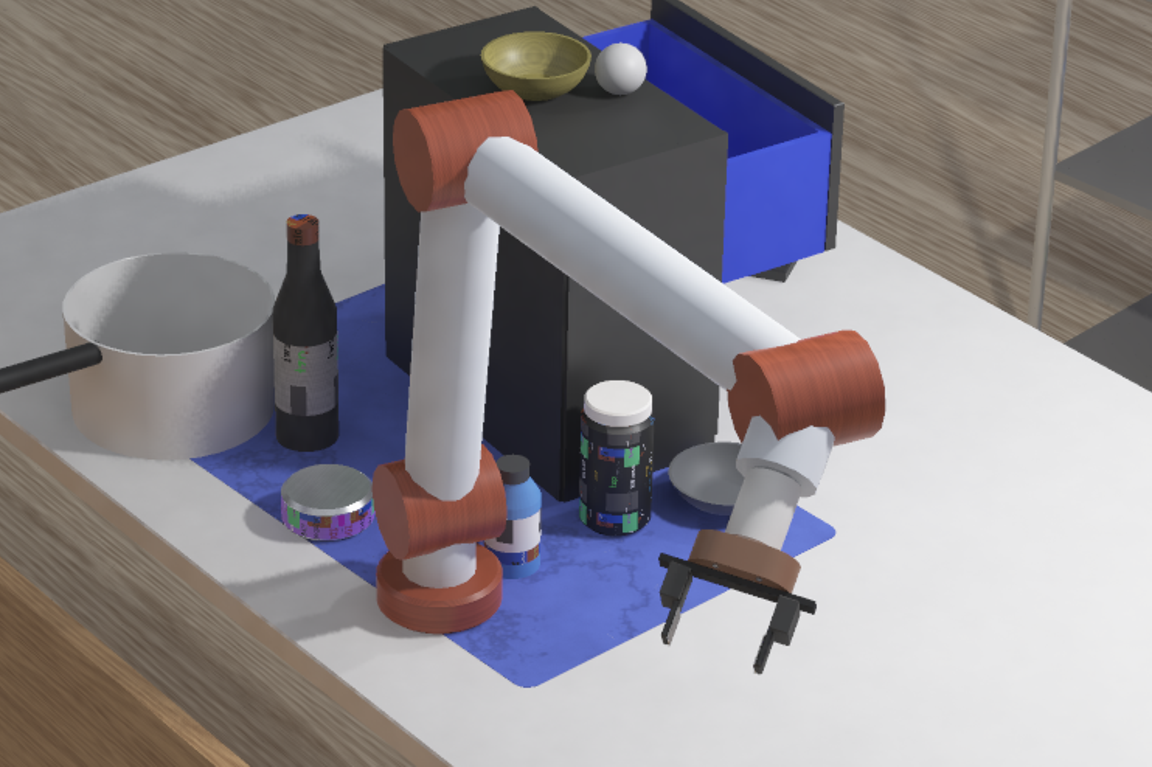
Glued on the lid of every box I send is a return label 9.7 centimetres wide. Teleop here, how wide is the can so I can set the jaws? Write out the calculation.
Distance ≈ 315.5 cm
Endpoints: (281, 503), (373, 503)
Apparent size = 373 - 281 = 92 px
Focal length ≈ 3480 px
True size = distance * apparent size / focal length = 315.5 * 92 / 3480 = 8.3 cm
